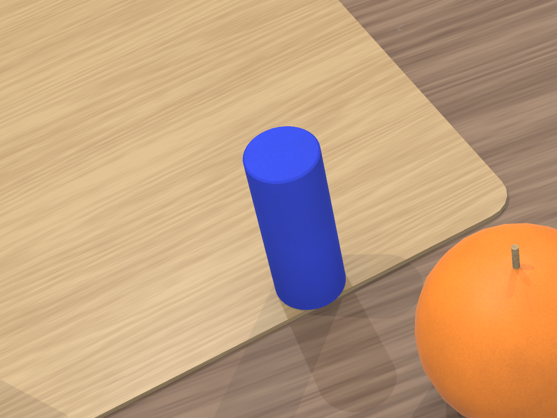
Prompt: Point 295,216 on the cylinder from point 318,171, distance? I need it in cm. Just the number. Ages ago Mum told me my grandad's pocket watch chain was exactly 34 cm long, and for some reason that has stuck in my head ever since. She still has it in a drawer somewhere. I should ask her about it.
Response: 2

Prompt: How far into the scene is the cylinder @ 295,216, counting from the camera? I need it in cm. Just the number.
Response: 55

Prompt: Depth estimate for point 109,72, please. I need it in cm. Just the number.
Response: 71

